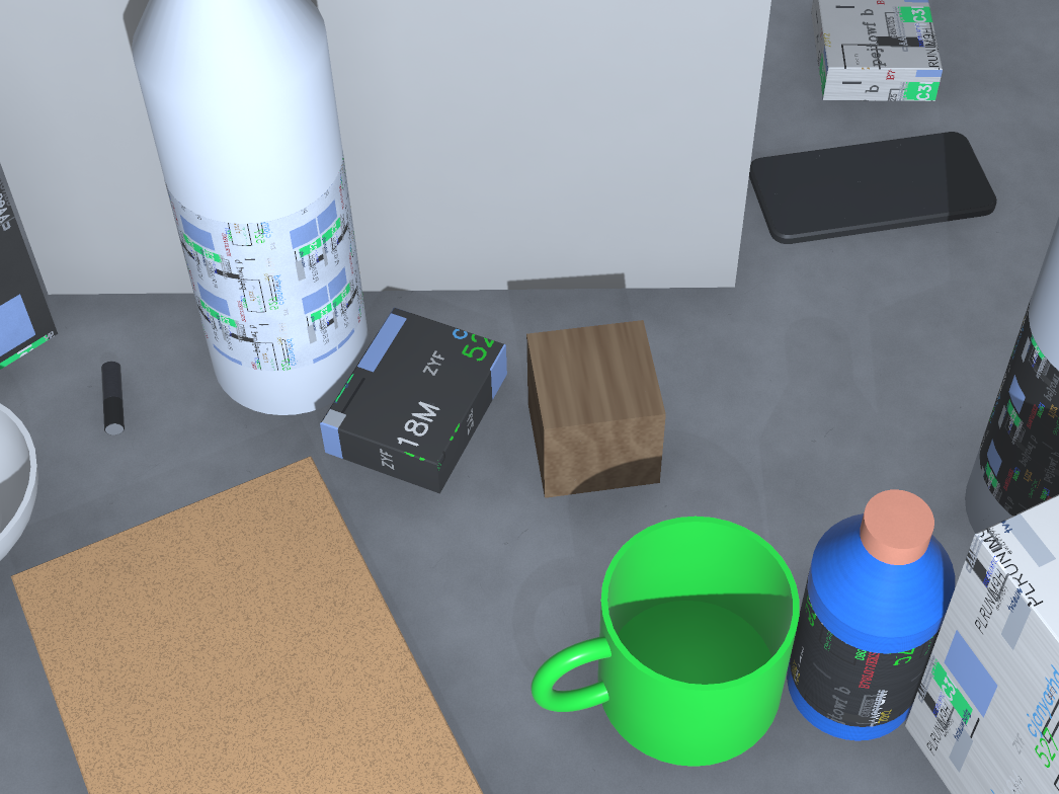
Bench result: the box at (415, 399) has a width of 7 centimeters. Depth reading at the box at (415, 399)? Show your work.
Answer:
True size: about 7.0 cm, as given
Edge pixels: (357, 365), (474, 431)
Size in pixels = sqrt((474 - 357)^2 + (431 - 365)^2) = 134 px
Focal length: about 1680 px
Depth = focal length * true size / size in pixels = 1680 * 7.0 / 134 = 87.8 cm
